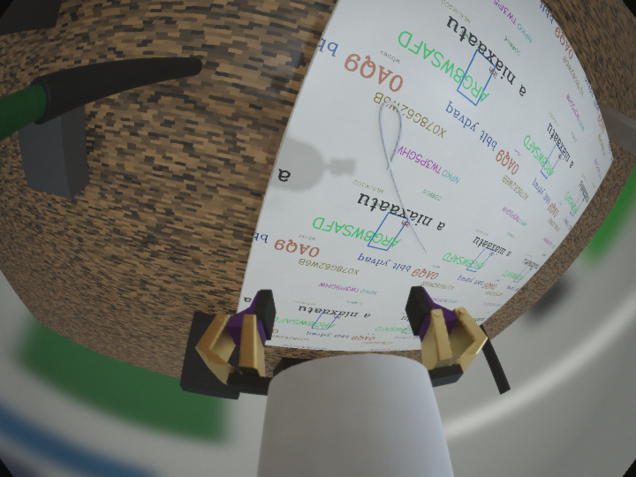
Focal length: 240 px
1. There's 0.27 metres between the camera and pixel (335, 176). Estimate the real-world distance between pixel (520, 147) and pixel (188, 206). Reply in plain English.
A string stretched from pixel (520, 147) to pixel (188, 206) would measure 1.122 metres.
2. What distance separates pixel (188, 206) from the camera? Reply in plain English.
Pixel (188, 206) sits 0.953 metres from the camera.
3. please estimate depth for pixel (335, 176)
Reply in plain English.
The depth of pixel (335, 176) is 0.27 metres.
